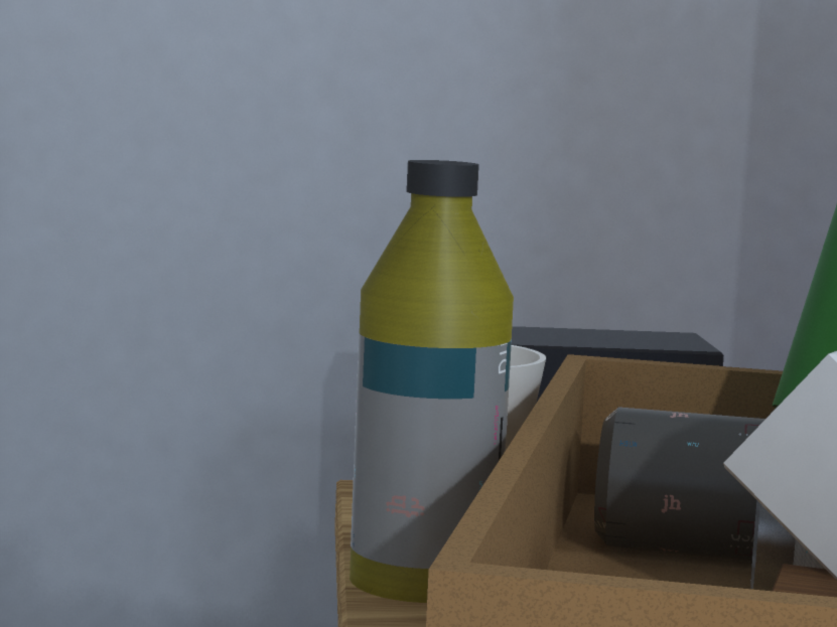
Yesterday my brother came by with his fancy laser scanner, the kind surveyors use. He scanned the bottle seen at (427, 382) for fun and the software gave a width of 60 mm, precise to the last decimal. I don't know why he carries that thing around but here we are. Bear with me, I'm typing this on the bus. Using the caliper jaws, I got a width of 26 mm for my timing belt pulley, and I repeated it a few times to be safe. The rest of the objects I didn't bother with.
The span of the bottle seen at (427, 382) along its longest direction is 176 mm.
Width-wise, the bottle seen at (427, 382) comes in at 60 mm.
